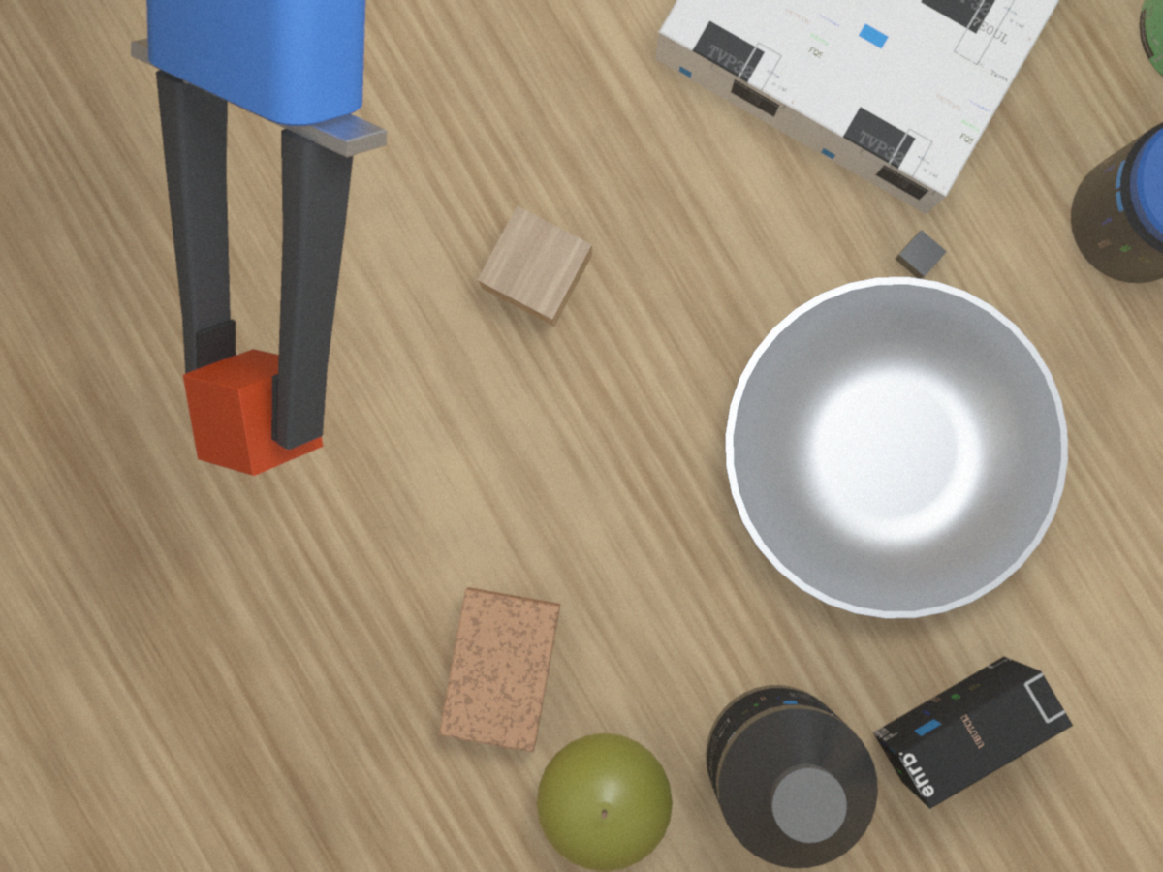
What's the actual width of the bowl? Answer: 15.9 centimetres
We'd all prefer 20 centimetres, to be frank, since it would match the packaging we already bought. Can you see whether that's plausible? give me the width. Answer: 15.9 centimetres
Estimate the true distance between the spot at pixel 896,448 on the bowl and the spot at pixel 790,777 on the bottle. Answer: 21.4 centimetres
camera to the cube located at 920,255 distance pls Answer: 93.9 centimetres
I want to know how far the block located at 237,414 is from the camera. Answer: 72 centimetres
